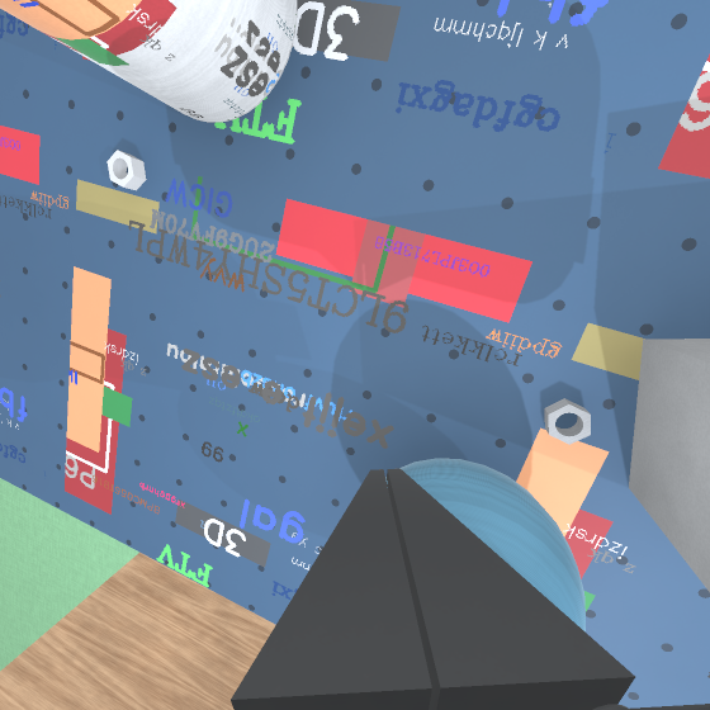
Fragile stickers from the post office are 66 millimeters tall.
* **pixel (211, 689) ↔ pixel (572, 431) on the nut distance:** 559 millimeters
